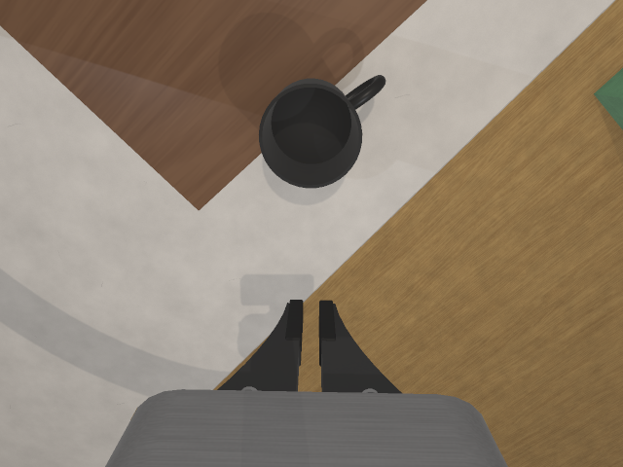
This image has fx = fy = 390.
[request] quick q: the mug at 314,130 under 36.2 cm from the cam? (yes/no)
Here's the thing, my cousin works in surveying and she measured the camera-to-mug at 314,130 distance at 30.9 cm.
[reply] yes
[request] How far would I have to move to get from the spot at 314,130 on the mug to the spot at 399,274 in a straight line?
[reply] 88 cm
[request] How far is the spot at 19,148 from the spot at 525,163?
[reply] 103.8 cm
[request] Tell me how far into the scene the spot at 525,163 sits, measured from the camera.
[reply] 98.7 cm
